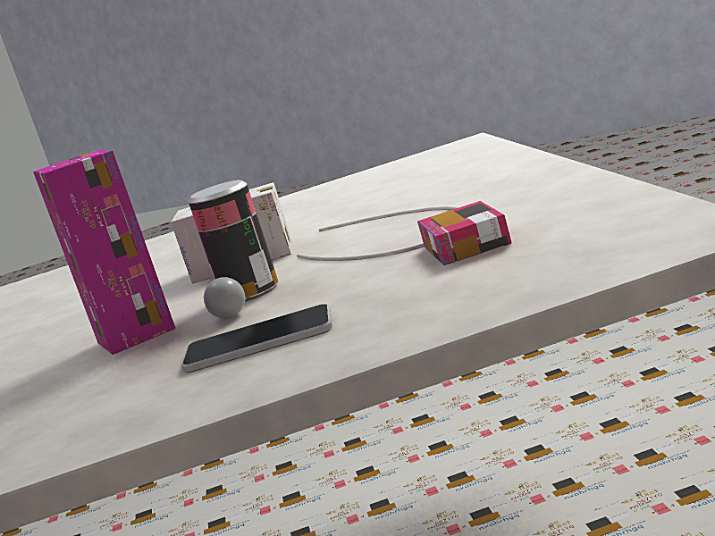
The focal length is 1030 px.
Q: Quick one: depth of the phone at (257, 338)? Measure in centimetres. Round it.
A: Roughly 95cm.
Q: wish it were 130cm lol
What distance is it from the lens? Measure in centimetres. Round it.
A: It's roughly 95cm from the lens.
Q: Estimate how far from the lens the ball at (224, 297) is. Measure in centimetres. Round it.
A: Close to 105cm.
